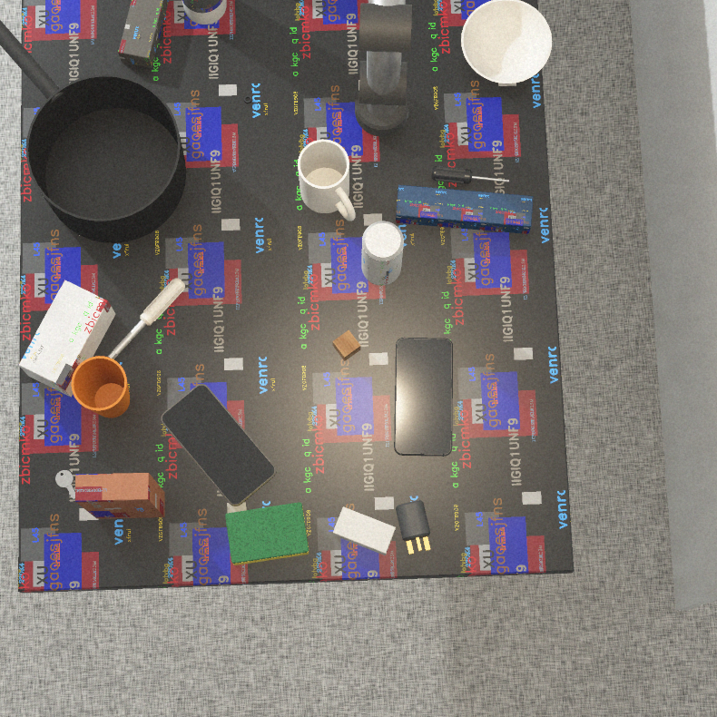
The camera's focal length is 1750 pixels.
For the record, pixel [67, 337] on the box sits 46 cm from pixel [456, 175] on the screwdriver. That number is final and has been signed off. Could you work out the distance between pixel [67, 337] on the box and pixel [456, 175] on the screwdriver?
Pixel [67, 337] on the box and pixel [456, 175] on the screwdriver are 46 cm apart.

